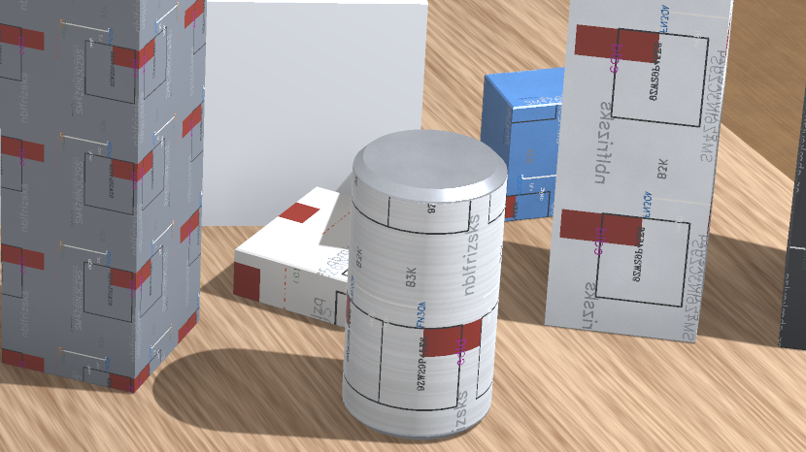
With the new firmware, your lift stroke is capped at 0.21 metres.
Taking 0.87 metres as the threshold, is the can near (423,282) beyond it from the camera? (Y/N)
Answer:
Y
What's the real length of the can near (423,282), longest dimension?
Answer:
My estimate is 0.13 metres.
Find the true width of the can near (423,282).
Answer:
I'd put it at 0.06 metres.
